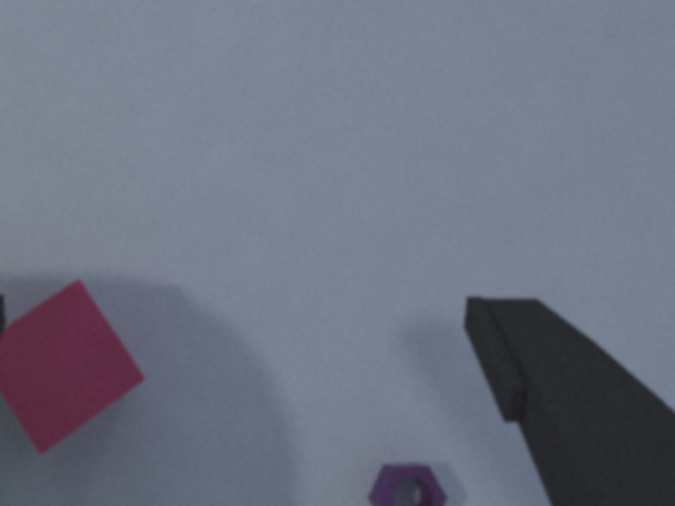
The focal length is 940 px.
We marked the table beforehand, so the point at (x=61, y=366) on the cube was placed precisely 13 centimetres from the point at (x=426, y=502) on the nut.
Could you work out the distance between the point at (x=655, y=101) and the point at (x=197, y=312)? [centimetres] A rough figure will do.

20 centimetres.

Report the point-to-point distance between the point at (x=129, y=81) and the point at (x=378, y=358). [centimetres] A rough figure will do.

13 centimetres.

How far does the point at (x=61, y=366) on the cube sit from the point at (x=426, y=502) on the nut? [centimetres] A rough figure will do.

13 centimetres.

